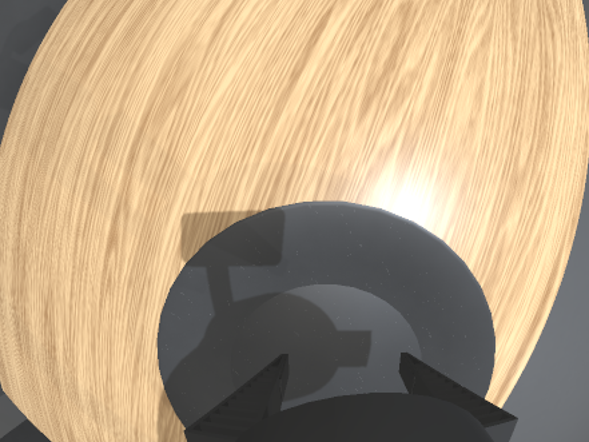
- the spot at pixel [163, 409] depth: 8 inches
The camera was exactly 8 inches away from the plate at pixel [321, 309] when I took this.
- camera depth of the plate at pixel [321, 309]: 8 inches
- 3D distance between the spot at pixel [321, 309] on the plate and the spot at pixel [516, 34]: 14 inches
